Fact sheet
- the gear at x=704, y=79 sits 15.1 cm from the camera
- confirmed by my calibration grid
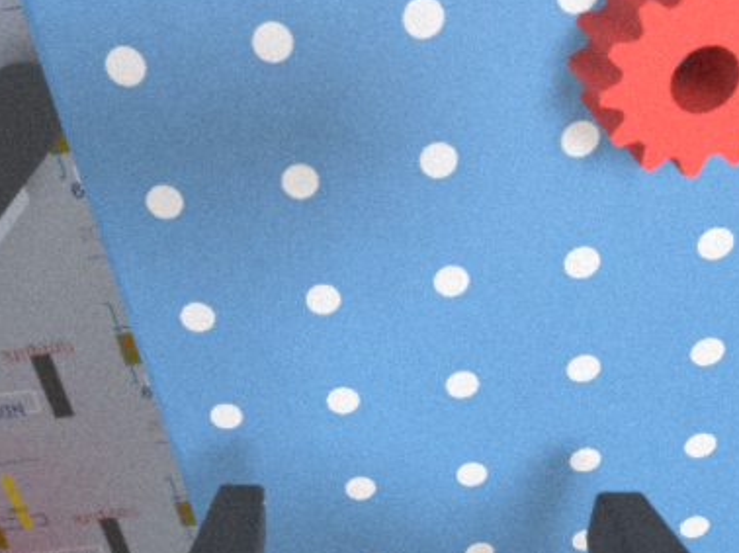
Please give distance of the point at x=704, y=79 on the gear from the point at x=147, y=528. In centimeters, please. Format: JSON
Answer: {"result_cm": 163.1}
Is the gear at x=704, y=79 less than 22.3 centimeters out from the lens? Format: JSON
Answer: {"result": true}
